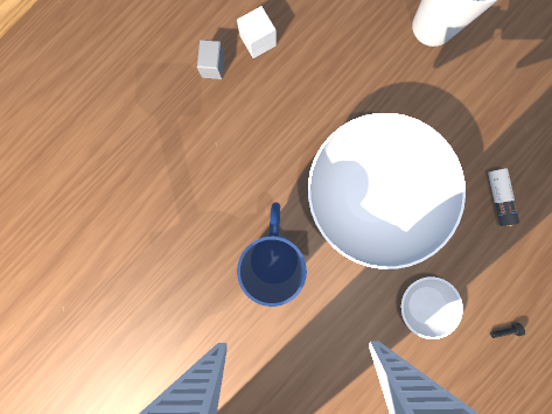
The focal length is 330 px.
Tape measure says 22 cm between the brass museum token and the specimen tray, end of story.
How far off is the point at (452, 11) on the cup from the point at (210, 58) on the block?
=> Somewhere around 27.8 cm.
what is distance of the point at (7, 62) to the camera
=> Roughly 44.1 cm from the viewpoint.
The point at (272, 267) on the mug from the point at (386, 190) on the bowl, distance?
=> Estimated: 17.7 cm.
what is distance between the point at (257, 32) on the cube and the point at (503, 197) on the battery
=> I get 36.5 cm.
